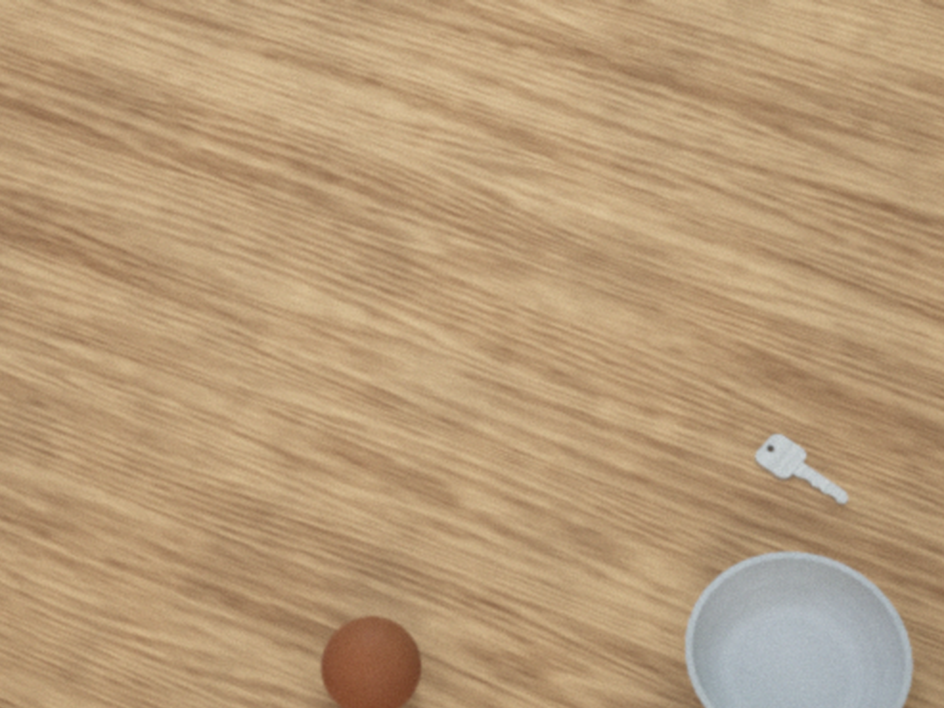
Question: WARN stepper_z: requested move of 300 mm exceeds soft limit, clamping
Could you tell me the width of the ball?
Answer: about 40 mm

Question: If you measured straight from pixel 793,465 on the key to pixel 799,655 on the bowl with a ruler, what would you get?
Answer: about 96 mm

